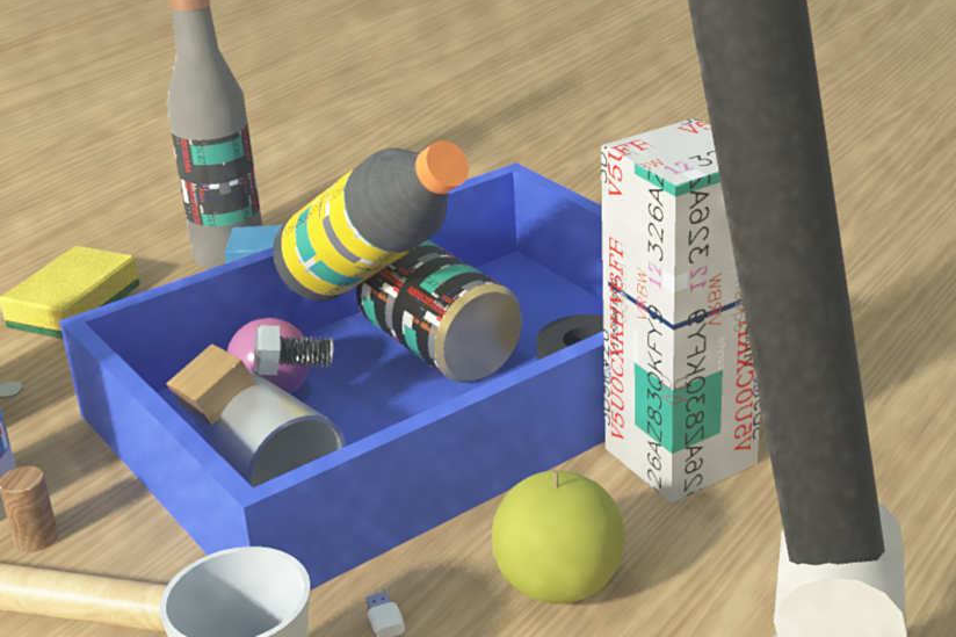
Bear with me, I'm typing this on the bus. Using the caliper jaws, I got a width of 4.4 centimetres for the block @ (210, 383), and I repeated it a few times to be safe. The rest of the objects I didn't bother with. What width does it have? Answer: 4.4 centimetres
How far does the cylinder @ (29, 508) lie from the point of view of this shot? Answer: around 81.3 centimetres
